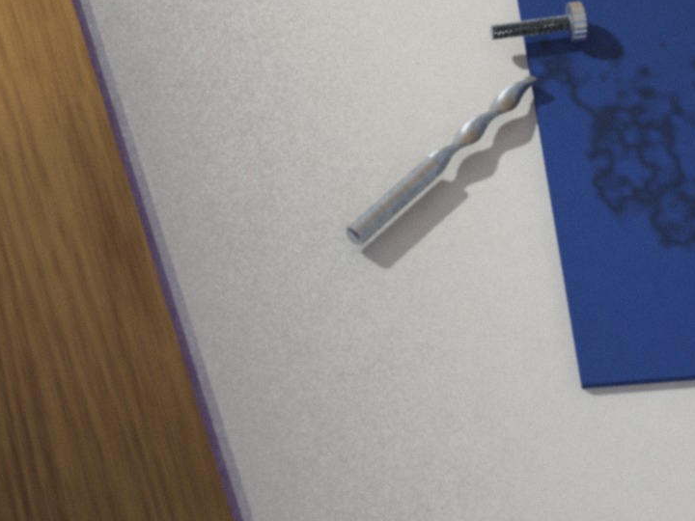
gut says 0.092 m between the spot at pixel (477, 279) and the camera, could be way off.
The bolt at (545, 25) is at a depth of 0.471 m.
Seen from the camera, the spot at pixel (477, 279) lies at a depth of 0.446 m.
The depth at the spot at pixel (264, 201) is 0.455 m.
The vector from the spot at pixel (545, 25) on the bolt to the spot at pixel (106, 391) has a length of 0.807 m.
